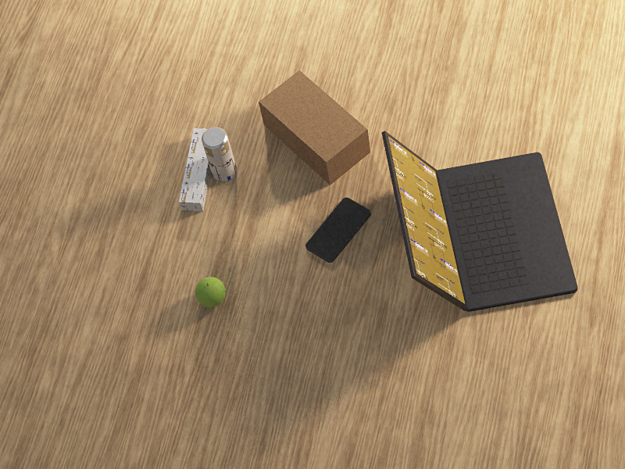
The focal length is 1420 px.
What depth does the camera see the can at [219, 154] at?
Depth: 9.4 feet.
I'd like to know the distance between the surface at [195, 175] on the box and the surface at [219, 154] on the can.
They're about 0.3 feet apart.
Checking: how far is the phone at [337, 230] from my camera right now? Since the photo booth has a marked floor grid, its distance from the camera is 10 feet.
That's 10 feet.
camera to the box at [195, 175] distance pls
That's 10.3 feet.
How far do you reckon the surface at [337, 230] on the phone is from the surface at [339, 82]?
Straight line: 1.3 feet.
